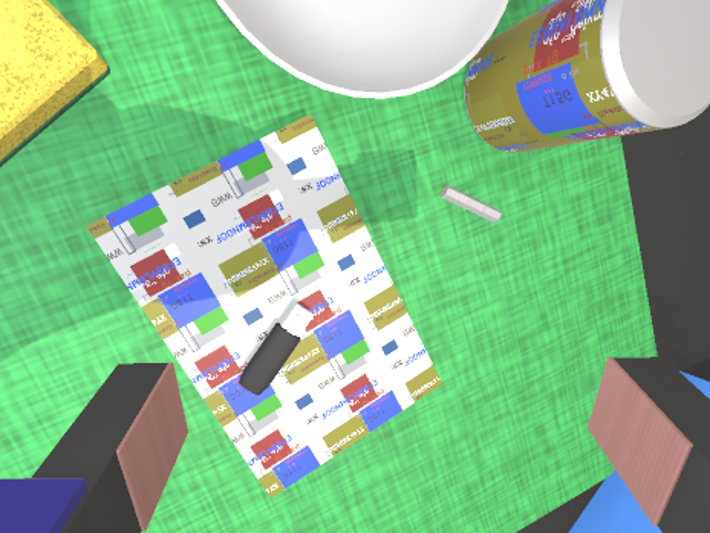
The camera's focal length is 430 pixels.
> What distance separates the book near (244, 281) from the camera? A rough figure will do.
roughly 0.23 m
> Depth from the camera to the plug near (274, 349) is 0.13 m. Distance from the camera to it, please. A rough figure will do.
0.13 m
